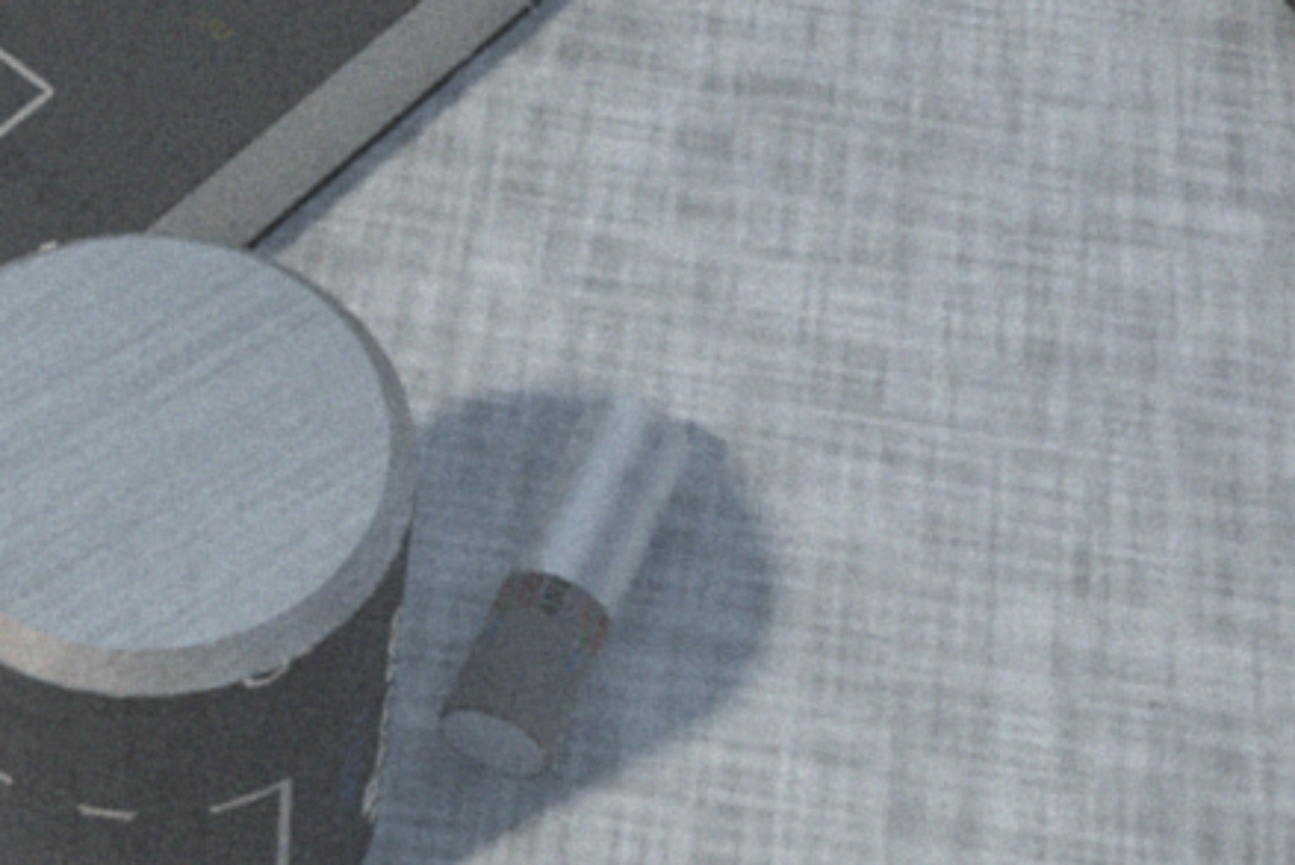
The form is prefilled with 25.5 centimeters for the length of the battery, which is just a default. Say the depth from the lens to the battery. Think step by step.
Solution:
True size ≈ 7.2 cm
Opposite edges: (483, 766), (646, 406)
Apparent size = √((646 − 483)² + (766 − 406)²) = 395 px
Focal length ≈ 2520 px
Depth = focal length × true size ÷ apparent size = 2520 × 7.2 ÷ 395 = 45.9 cm
